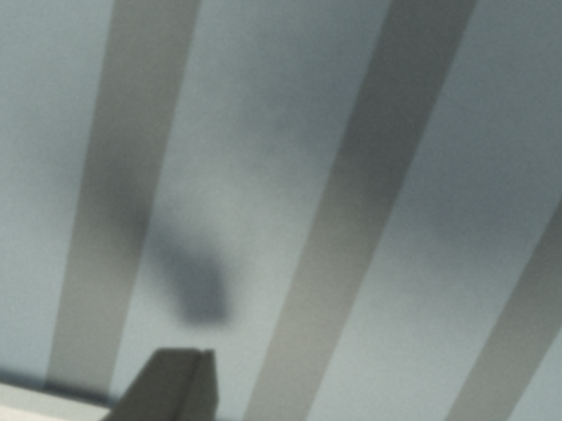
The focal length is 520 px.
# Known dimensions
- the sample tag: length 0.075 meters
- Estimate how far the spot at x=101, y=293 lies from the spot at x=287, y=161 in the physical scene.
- 0.049 meters
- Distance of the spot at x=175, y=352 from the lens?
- 0.097 meters
